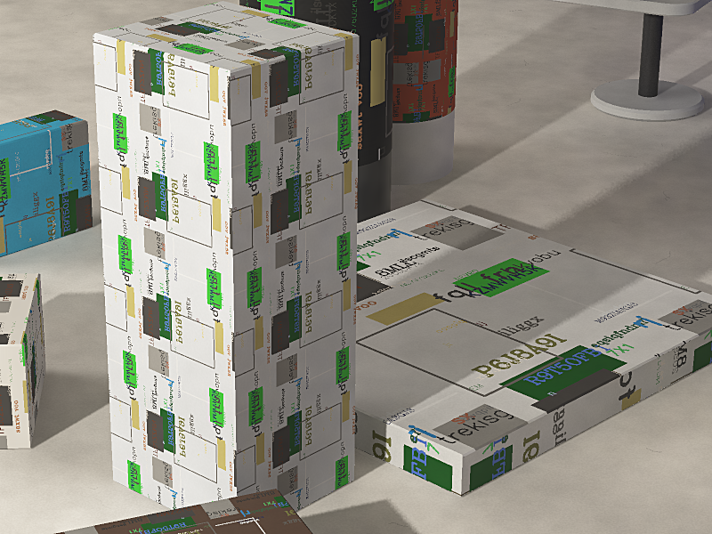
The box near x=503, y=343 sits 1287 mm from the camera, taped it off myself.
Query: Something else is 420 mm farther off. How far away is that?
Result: 1707 mm
